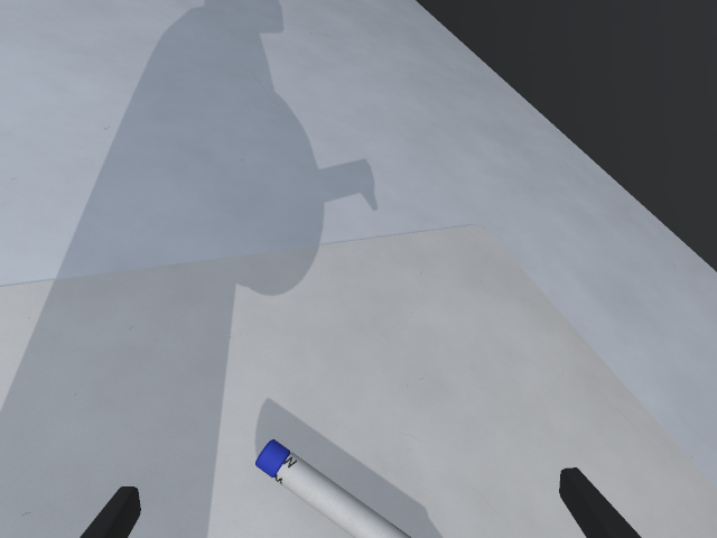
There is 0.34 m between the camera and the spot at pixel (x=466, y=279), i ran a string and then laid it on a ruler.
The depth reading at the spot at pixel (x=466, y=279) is 0.34 m.
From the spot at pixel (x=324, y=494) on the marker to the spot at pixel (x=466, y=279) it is 0.187 m.
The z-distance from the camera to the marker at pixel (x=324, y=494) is 0.196 m.
